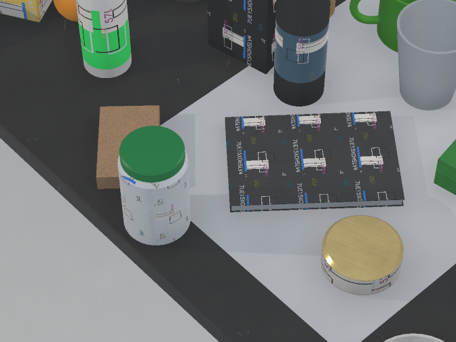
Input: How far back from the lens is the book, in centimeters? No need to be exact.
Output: About 149 centimetres
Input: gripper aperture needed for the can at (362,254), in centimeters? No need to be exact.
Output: About 8 centimetres
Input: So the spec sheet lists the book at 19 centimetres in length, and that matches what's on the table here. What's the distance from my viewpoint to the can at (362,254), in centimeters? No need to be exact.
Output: About 137 centimetres
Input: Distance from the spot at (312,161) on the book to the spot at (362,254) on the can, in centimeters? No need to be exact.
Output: About 15 centimetres
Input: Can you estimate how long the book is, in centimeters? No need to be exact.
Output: 19 centimetres
